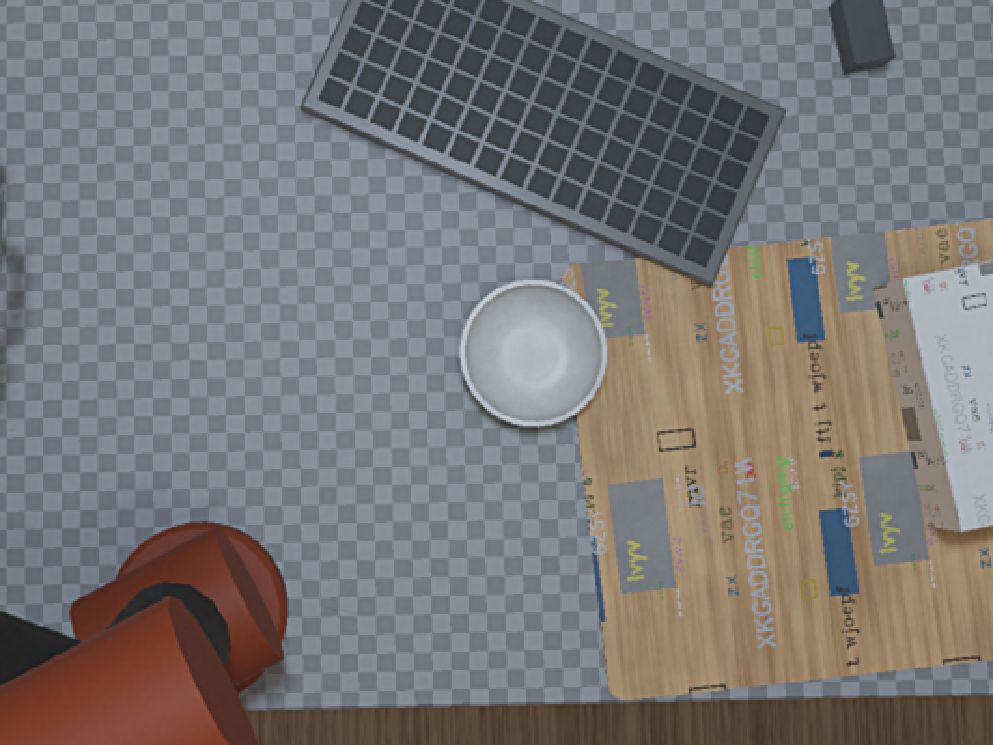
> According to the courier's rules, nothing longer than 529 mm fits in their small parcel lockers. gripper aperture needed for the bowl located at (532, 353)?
95 mm
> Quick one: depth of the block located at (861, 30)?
1068 mm
